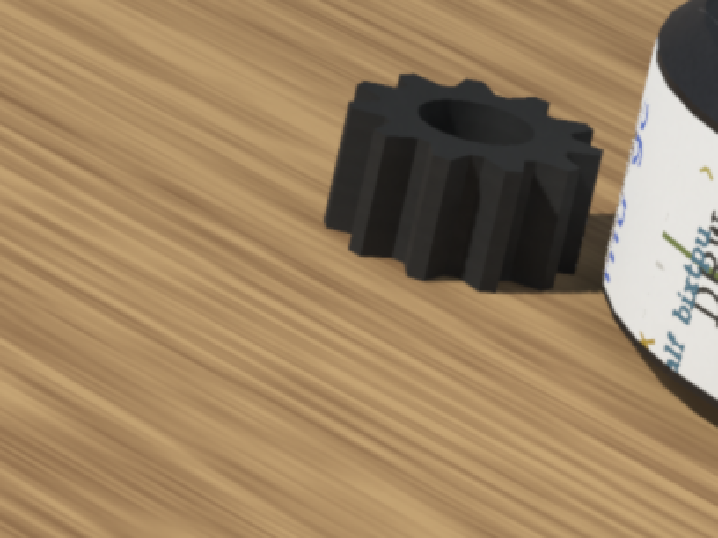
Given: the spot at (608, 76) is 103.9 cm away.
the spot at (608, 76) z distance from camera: 103.9 cm
